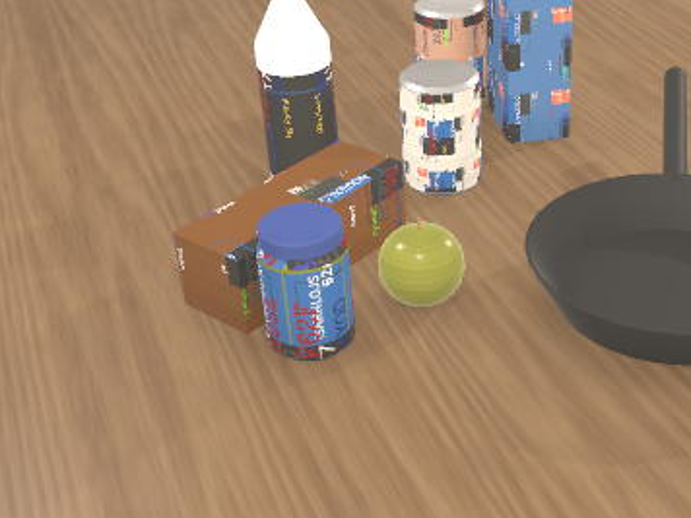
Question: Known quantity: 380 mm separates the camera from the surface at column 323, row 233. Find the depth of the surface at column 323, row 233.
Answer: 380 mm.

